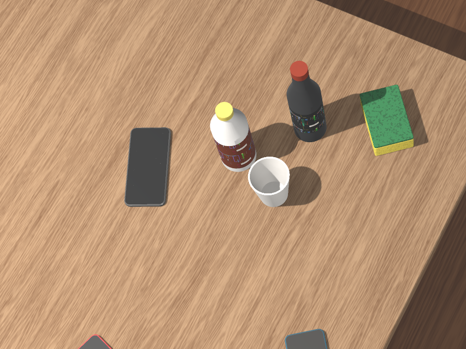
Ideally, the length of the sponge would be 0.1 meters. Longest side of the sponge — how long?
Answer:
0.12 meters
